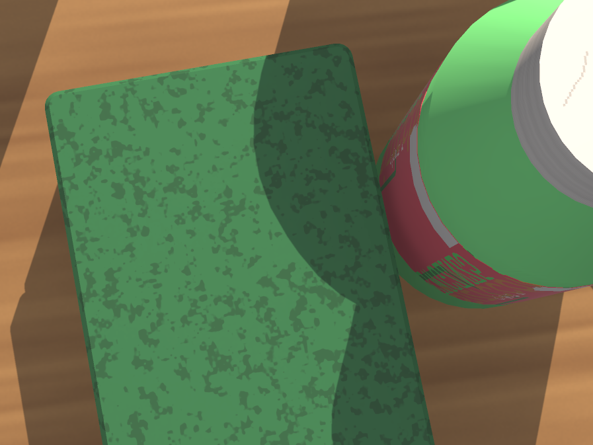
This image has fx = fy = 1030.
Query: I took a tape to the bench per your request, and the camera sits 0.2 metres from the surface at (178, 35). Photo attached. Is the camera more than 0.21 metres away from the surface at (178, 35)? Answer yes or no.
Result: no
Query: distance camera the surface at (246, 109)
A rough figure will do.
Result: The range from the camera to the surface at (246, 109) is 0.17 metres.
